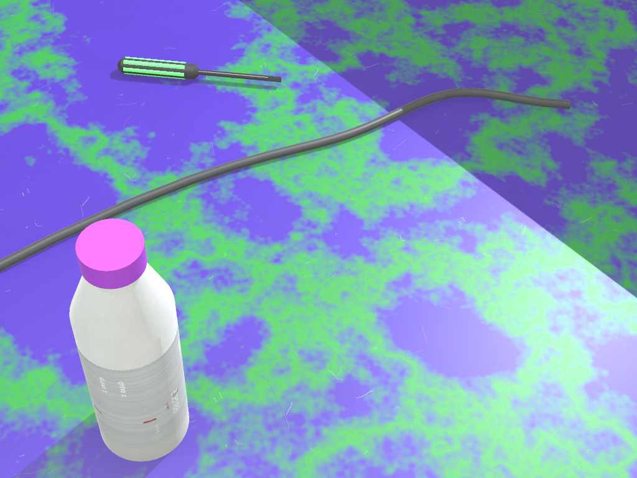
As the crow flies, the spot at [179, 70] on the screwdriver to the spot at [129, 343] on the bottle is 33.1 cm.
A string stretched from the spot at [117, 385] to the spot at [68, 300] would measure 14.5 cm.
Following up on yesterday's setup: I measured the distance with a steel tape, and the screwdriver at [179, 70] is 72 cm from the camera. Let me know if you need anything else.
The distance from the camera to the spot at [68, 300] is 59.2 cm.
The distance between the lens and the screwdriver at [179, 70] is 72 cm.
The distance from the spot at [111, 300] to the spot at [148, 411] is 8.4 cm.
